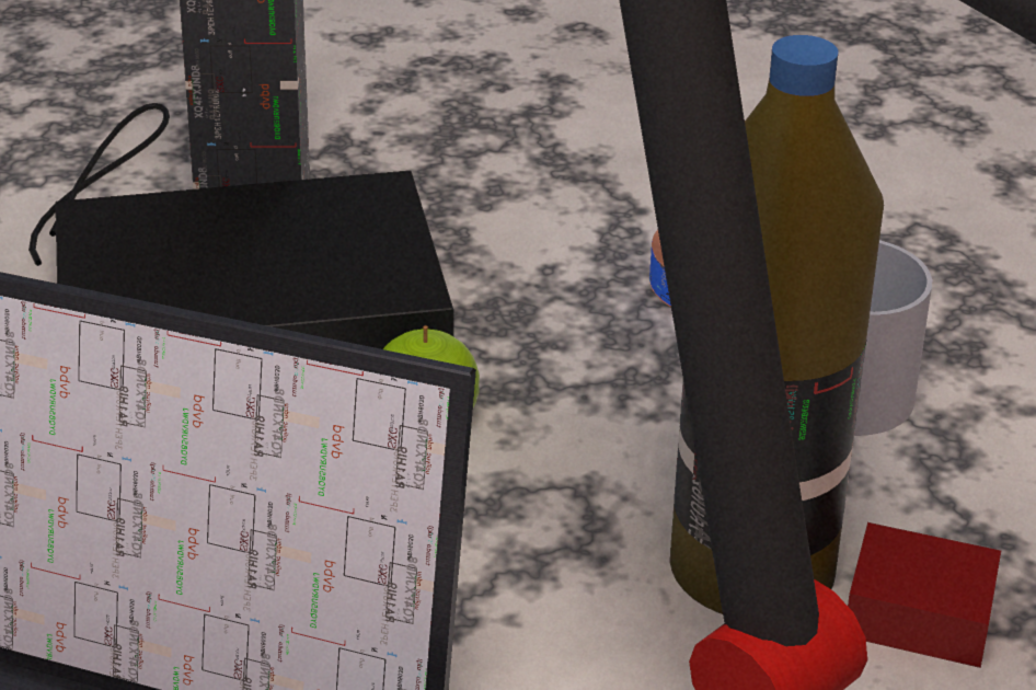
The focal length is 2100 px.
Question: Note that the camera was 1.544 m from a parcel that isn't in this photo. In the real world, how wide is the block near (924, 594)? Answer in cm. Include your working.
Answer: Distance from the camera ~ 106.1 cm
Opposite edges: (853, 579), (990, 609)
Size in the image = sqrt((990 - 853)**2 + (609 - 579)**2) = 140 px
Actual size = distance from the camera * size in the image / focal length = 106.1 * 140 / 2100 = 7.1 cm
